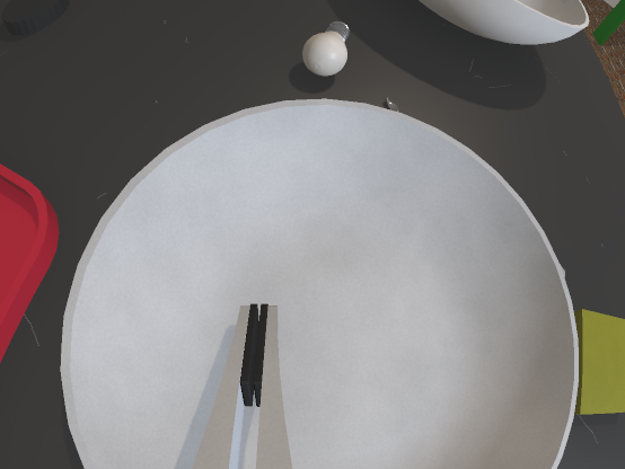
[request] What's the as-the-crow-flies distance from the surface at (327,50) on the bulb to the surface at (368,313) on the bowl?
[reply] about 0.12 meters
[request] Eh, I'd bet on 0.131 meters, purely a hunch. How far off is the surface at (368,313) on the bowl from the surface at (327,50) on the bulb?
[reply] about 0.12 meters
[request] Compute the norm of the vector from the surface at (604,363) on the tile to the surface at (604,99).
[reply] about 0.253 meters
